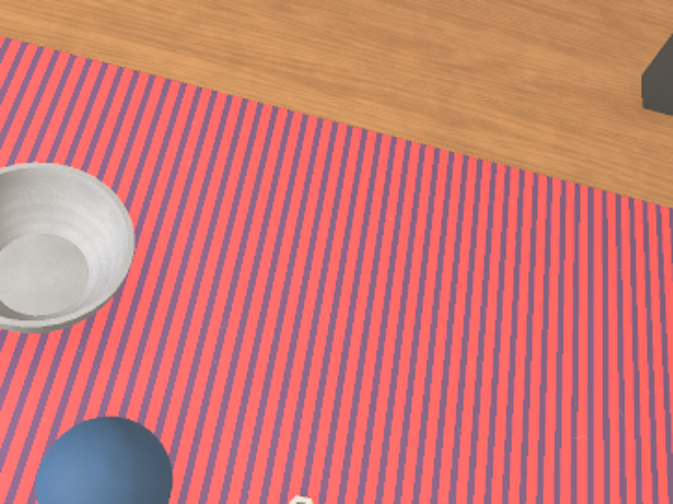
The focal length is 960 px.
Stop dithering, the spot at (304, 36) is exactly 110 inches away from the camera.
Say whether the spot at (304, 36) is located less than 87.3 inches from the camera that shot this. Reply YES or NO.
NO
